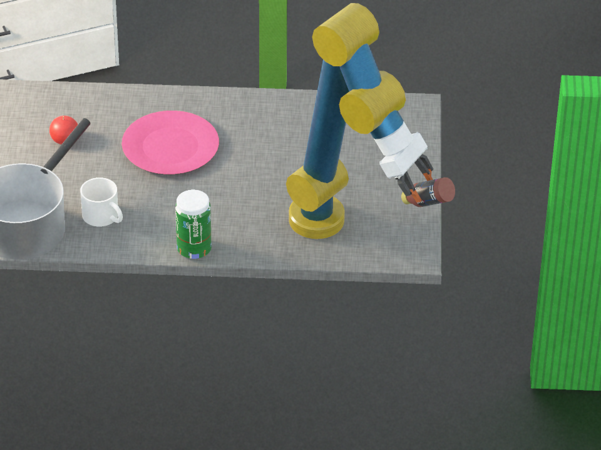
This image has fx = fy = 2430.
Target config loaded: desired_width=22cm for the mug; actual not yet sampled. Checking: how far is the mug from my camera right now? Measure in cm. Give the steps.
Actual size ≈ 8.5 cm
Endpoints: (81, 205), (117, 198)
Size in pixels = √((117 − 81)² + (205 − 198)²) = 37 px
Distance = focal length × actual size / size in pixels = 2430 × 8.5 / 37 = 558.2 cm
